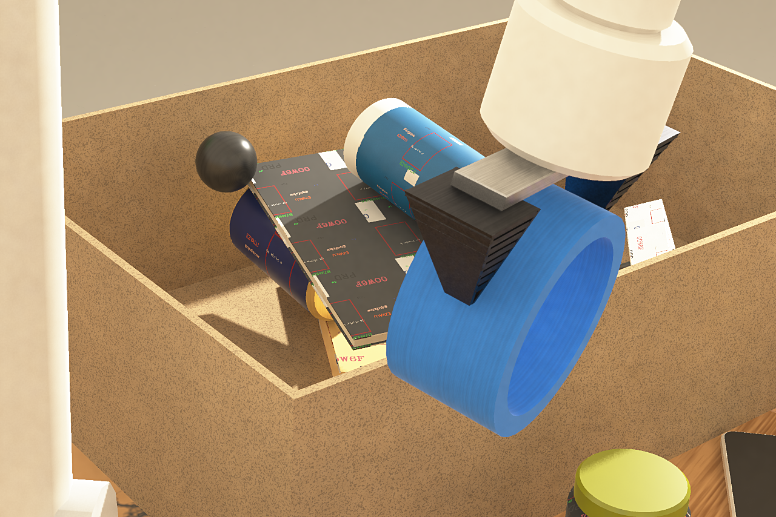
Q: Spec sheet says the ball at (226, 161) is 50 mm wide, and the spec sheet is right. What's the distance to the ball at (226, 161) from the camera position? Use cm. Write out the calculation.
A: Actual size ≈ 5.0 cm, as given
Opposite edges: (195, 161), (257, 161)
Size in the image = 257 − 195 = 62 px
Focal length ≈ 1550 px
Distance from the camera = focal length × actual size ÷ size in the image = 1550 × 5.0 ÷ 62 = 125.0 cm
